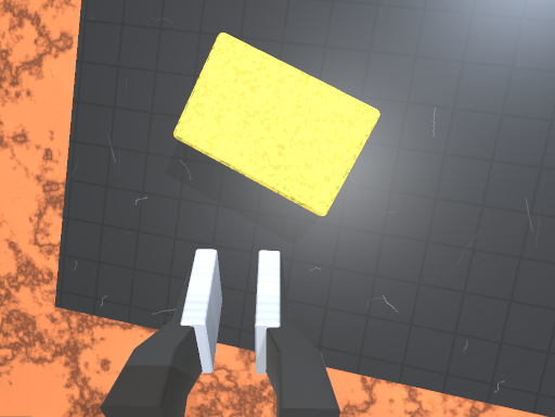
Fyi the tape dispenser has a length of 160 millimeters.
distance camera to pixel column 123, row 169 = 266 millimeters
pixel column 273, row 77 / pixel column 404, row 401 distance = 209 millimeters
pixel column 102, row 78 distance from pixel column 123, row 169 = 60 millimeters
